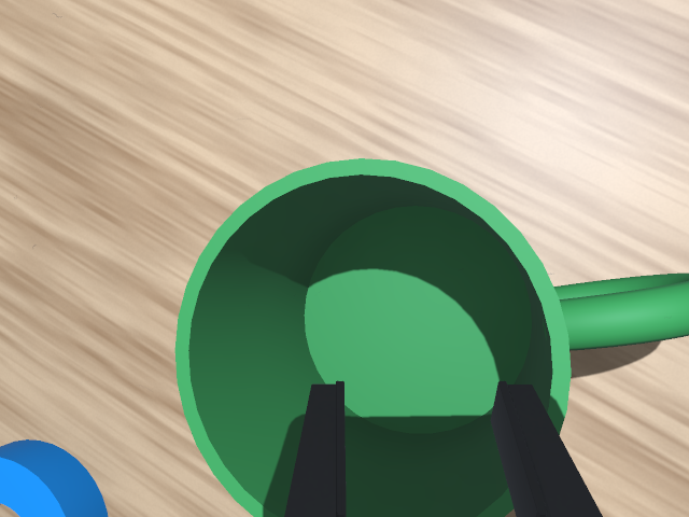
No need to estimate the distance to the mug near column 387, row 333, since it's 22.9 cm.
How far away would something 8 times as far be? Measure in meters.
1.832

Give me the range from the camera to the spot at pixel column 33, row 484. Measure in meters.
0.245

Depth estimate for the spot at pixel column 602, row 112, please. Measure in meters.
0.215

